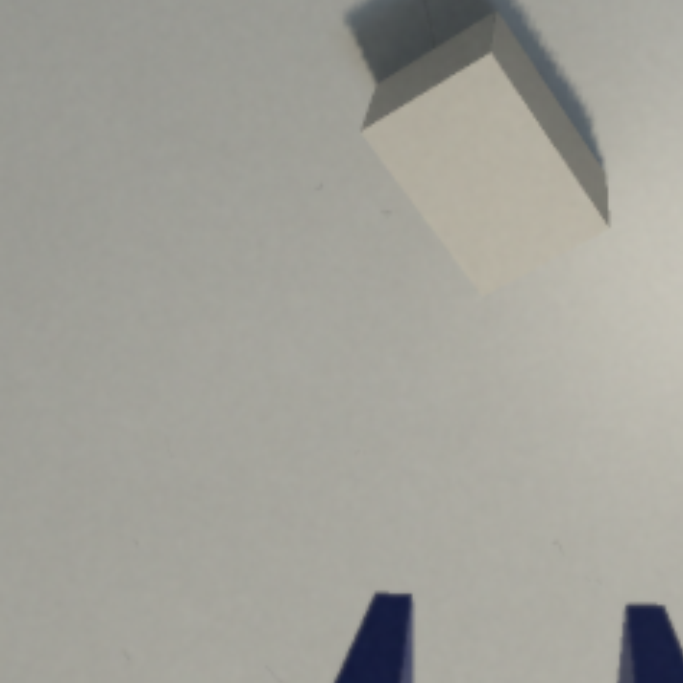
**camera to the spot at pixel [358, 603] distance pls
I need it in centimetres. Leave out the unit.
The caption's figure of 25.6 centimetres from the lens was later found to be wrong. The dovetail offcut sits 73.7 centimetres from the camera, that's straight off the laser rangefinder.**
32.2

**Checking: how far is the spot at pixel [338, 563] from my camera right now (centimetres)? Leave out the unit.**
31.6

